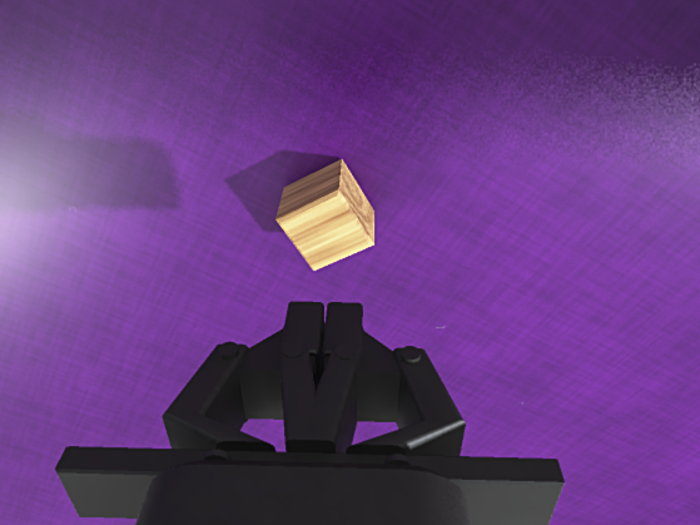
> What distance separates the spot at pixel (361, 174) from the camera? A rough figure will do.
20 centimeters
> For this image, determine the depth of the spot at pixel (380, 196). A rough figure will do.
21 centimeters
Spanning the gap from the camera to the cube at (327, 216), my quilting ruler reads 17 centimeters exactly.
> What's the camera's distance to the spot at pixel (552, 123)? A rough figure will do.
17 centimeters
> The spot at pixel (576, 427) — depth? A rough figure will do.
26 centimeters
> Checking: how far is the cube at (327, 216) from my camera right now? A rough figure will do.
17 centimeters
